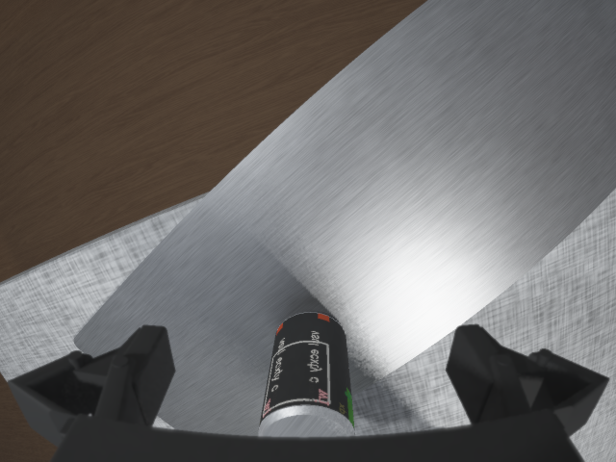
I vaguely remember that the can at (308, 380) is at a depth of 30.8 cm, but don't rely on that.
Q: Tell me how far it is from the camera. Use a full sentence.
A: Along the camera's viewing axis, the can at (308, 380) is 24 cm out.
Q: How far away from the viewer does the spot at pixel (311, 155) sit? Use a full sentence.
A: The z-distance from the camera to the spot at pixel (311, 155) is 28.3 cm.
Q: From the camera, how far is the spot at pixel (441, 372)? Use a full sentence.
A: The z-distance from the camera to the spot at pixel (441, 372) is 35.4 cm.
